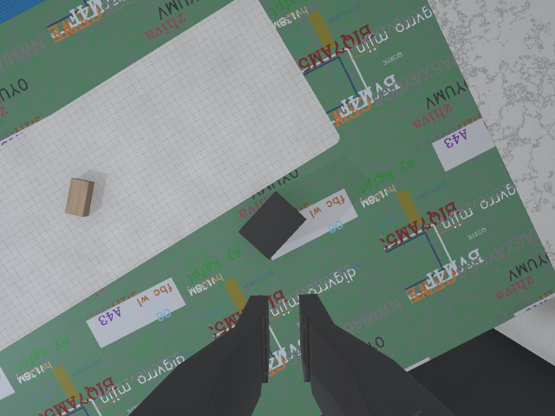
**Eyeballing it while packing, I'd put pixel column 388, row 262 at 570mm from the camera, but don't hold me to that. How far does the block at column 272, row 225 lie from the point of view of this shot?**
381mm.

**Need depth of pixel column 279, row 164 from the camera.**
431mm.

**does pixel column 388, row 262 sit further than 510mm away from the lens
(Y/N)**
N.

